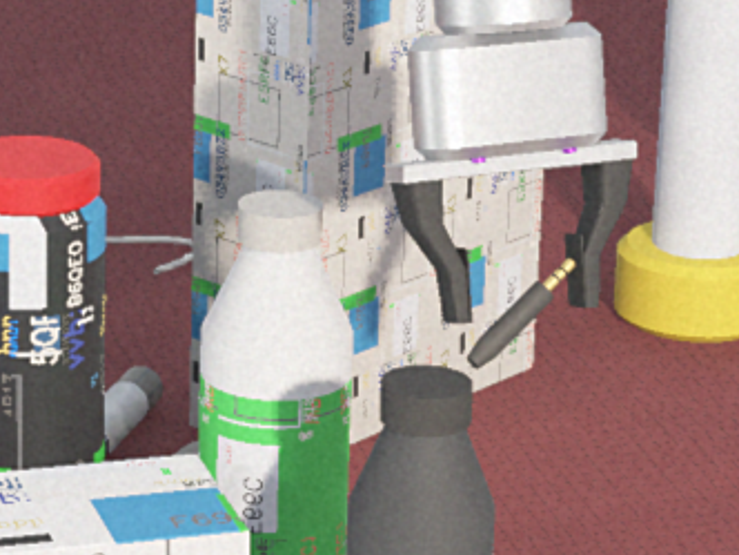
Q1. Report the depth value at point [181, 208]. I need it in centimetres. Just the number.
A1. 175.1

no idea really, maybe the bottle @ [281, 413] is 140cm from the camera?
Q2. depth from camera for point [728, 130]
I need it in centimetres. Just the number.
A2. 158.7

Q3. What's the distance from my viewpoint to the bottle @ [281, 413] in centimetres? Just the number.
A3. 128.2

